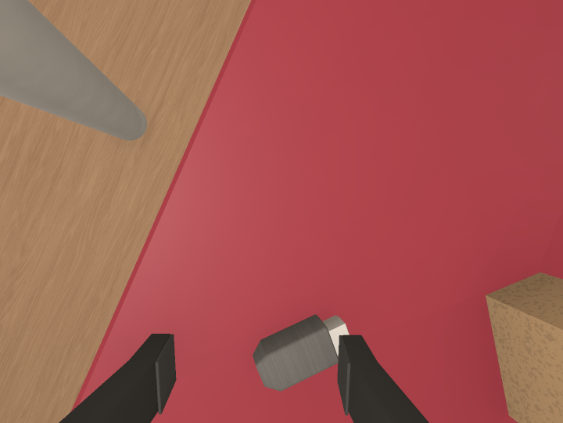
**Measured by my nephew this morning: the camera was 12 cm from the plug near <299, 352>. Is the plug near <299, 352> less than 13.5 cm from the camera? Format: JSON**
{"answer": true}

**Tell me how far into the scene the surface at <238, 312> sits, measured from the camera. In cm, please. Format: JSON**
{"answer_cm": 12.7}

